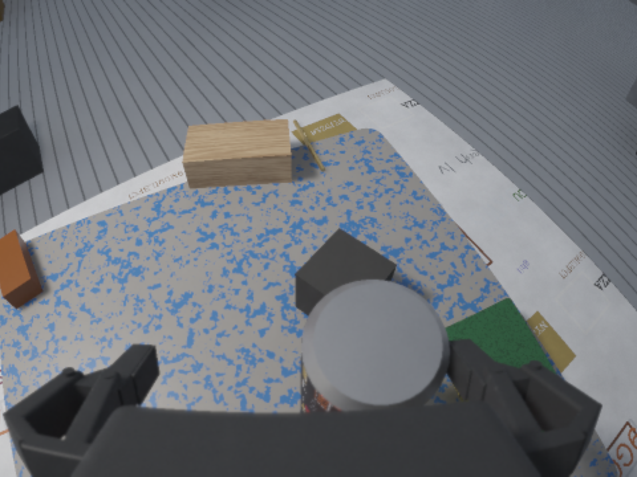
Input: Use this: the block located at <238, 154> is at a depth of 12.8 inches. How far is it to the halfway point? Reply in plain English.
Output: It works out to 6.4 inches.
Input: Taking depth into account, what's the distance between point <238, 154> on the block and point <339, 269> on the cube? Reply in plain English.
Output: I get 5.4 inches.
